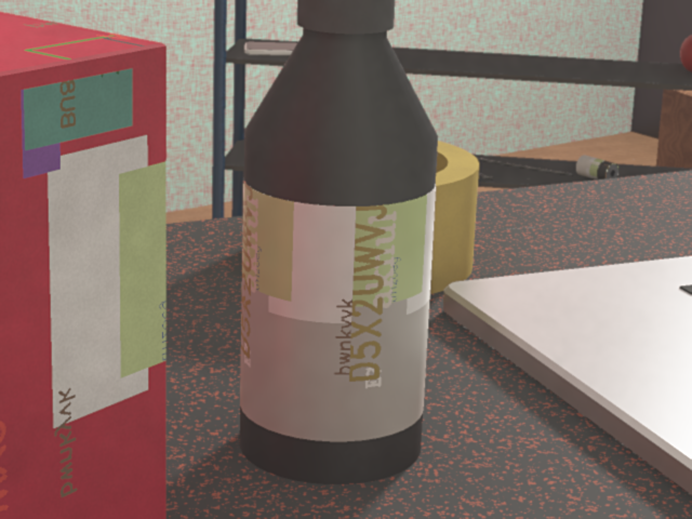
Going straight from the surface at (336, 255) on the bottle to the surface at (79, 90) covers 12 centimetres.
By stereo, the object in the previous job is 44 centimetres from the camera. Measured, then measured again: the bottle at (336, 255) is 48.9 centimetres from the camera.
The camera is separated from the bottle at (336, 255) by 48.9 centimetres.
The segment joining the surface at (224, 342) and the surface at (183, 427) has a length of 8.2 centimetres.
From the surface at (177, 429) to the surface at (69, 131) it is 17.8 centimetres.
